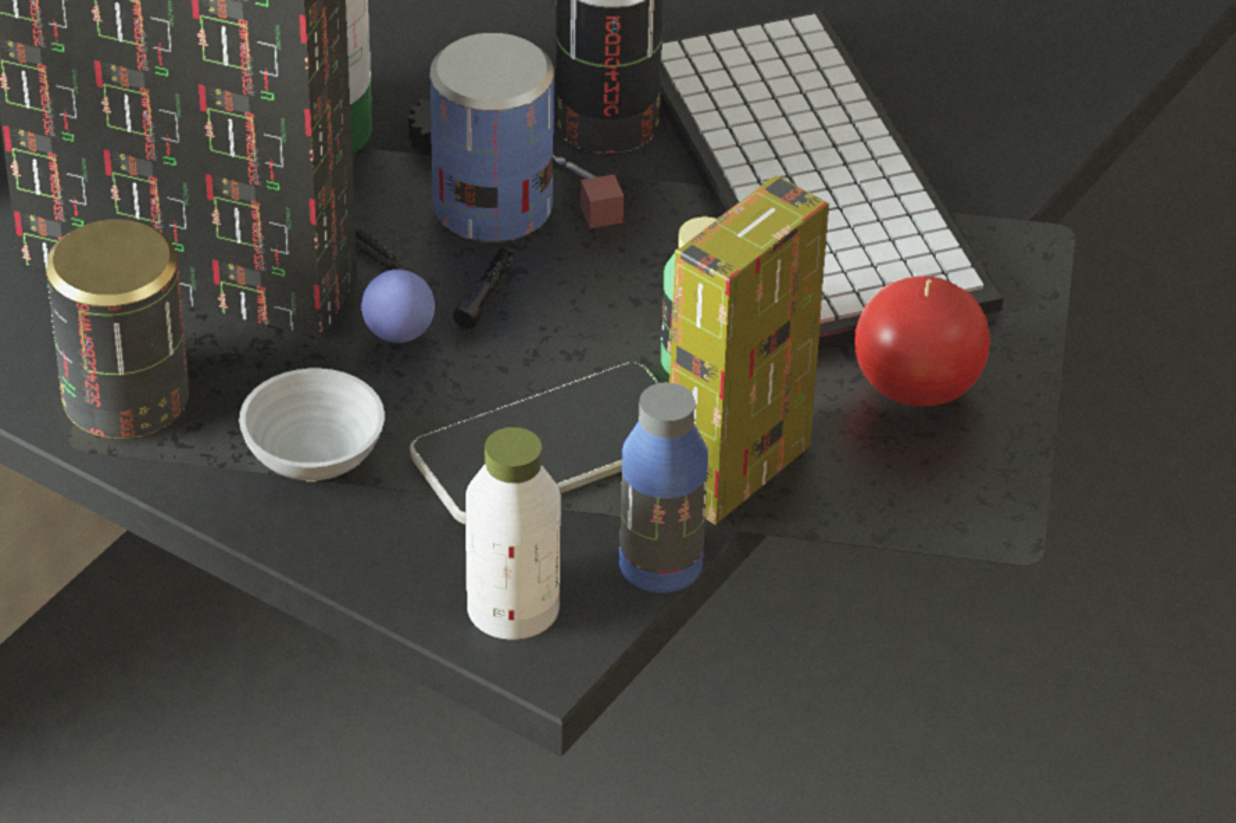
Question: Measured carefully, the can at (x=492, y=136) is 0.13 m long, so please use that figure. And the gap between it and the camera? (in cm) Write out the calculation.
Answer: Physical span ≈ 13.0 cm, as given
Opposite edges: (492, 34), (492, 242)
Span in the image = 242 - 34 = 208 px
Focal length ≈ 3580 px
Distance from the camera = focal length × physical span / span in the image = 3580 × 13.0 / 208 = 223.8 cm
